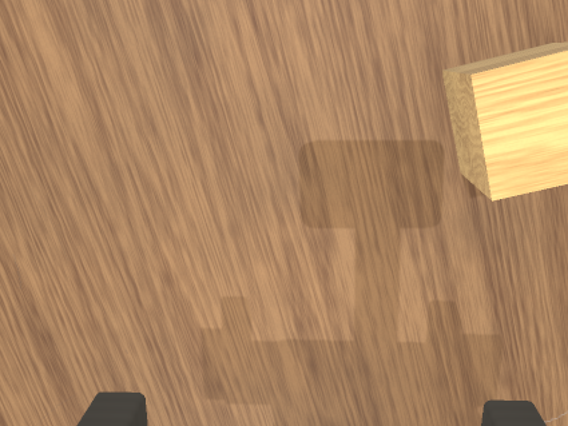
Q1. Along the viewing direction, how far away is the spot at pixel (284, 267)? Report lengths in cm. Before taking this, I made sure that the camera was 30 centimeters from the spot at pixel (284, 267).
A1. 30 cm

